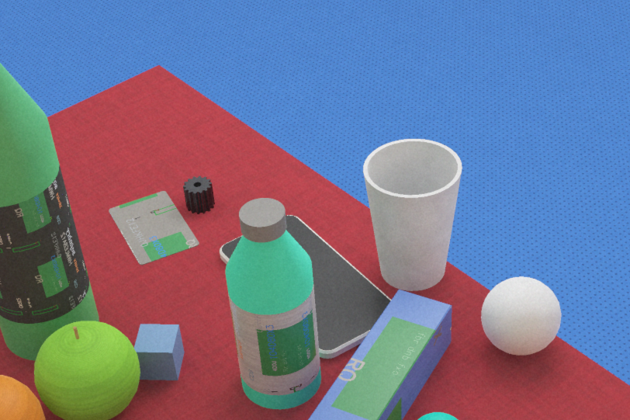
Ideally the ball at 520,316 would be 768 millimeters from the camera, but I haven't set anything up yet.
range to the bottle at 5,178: 788 millimeters.
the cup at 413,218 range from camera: 864 millimeters.
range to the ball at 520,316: 826 millimeters.
